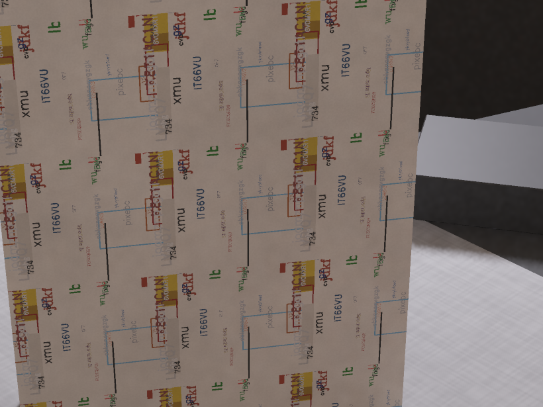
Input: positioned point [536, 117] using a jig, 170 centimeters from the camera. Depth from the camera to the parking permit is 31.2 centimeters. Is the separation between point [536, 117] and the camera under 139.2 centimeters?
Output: nope
